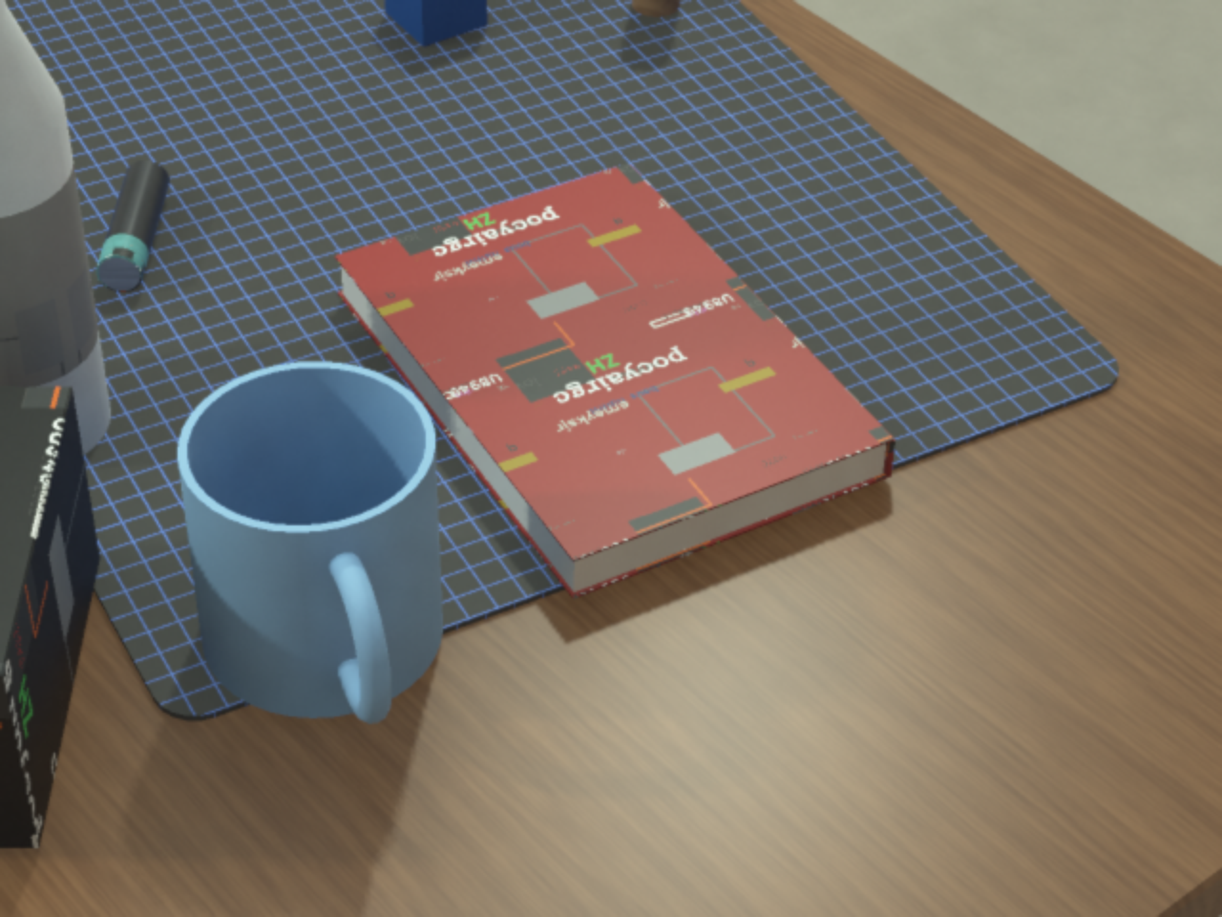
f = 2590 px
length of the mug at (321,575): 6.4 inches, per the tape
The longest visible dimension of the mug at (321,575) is 6.4 inches.
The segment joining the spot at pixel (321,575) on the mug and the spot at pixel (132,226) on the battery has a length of 14.7 inches.
